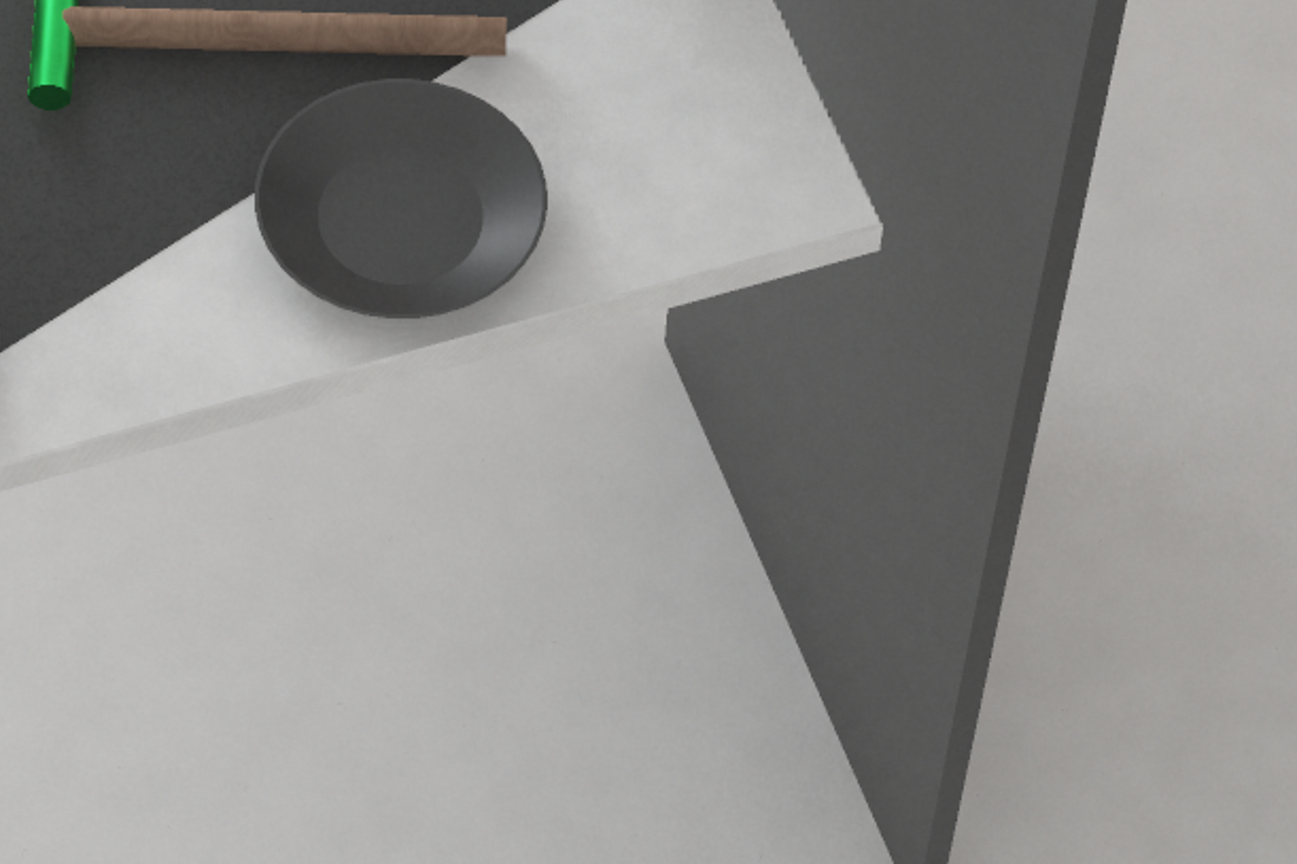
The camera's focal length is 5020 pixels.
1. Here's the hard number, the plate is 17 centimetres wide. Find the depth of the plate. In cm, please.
296 centimetres
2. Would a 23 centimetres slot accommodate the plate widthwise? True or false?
true
